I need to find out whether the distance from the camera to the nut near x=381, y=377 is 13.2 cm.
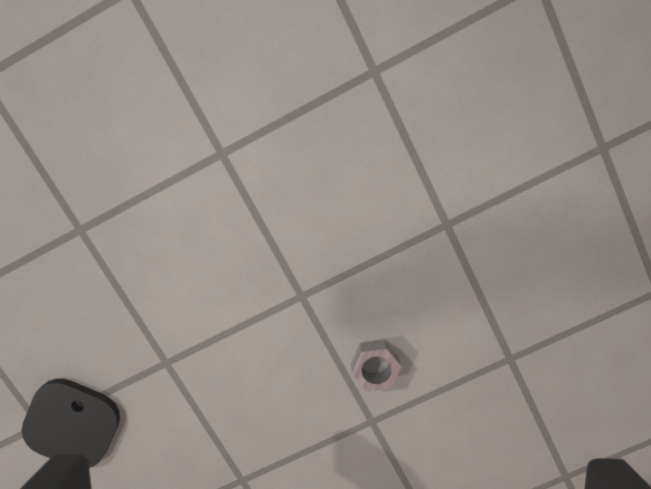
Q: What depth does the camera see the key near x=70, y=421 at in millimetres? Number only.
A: 165
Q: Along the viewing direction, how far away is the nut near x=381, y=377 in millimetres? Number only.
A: 161
